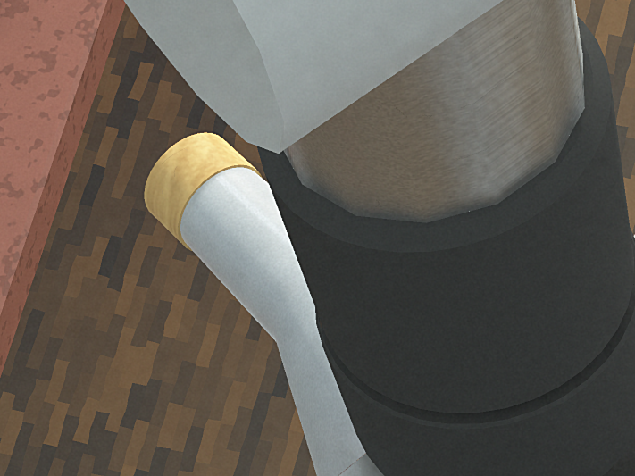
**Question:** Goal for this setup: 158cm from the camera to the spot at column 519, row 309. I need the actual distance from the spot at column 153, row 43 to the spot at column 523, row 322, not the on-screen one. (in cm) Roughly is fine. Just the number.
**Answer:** 125

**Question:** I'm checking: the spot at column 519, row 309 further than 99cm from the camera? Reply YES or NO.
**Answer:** NO

